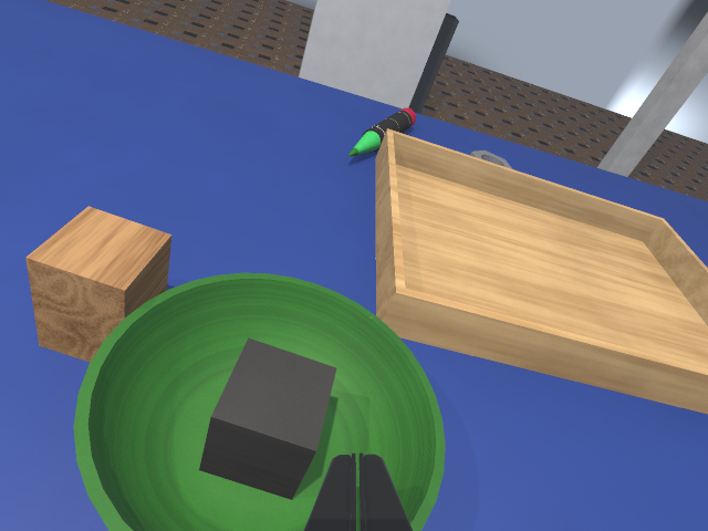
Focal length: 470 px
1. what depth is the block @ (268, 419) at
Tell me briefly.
The depth of the block @ (268, 419) is 127 millimetres.
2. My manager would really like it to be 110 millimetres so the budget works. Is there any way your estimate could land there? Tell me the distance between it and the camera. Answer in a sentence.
The camera sees the block @ (268, 419) at a depth of 127 millimetres.
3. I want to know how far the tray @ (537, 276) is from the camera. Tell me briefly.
The camera is separated from the tray @ (537, 276) by 289 millimetres.
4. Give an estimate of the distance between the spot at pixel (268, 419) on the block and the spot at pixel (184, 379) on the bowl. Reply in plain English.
Straight-line distance, the spot at pixel (268, 419) on the block to the spot at pixel (184, 379) on the bowl: 45 millimetres.
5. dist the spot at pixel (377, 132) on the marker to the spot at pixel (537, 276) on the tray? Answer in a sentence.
The Euclidean distance from the spot at pixel (377, 132) on the marker to the spot at pixel (537, 276) on the tray measures 153 millimetres.
